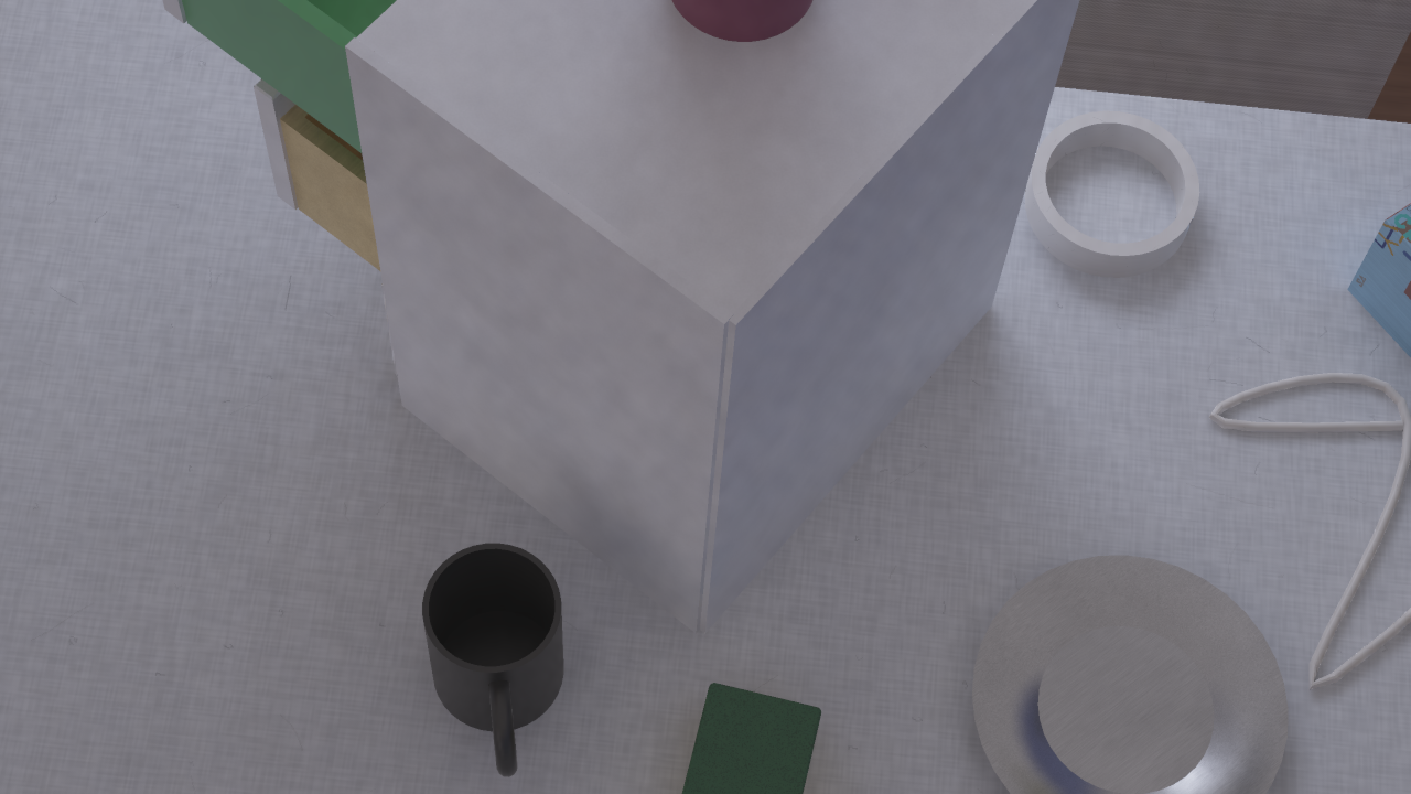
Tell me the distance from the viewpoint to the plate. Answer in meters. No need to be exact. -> About 1.3 metres.
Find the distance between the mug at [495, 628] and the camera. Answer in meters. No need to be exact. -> 1.3 metres or so.
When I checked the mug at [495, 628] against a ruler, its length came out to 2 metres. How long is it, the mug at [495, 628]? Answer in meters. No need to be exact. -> 2 metres can't be right. It looks like about 0.1 metres.
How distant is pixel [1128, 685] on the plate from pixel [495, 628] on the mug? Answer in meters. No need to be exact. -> Around 0.3 metres, point to point.
